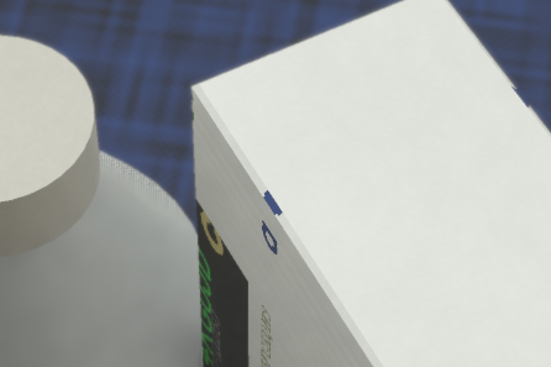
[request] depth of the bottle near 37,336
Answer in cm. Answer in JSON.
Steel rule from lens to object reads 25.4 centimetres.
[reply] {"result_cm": 25.4}
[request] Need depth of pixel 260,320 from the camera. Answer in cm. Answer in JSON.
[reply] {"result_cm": 23.9}
